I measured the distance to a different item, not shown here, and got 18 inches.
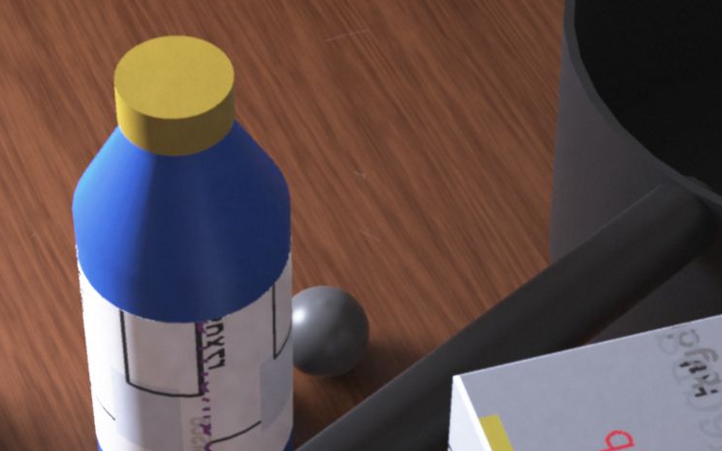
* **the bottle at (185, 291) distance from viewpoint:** 25 inches
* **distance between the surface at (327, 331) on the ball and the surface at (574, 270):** 4 inches
